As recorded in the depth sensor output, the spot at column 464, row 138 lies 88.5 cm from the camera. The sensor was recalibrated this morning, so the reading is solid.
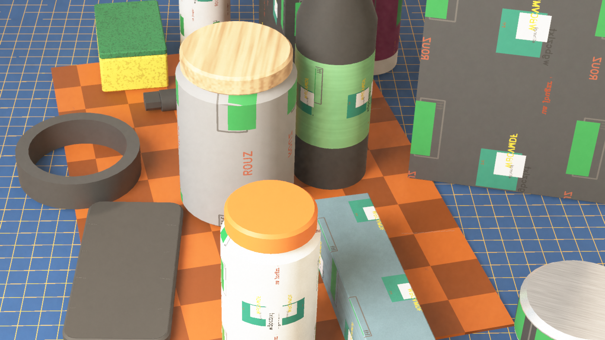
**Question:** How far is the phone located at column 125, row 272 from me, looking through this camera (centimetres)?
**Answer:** 80.6

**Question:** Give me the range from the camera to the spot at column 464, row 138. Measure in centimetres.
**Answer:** 88.5

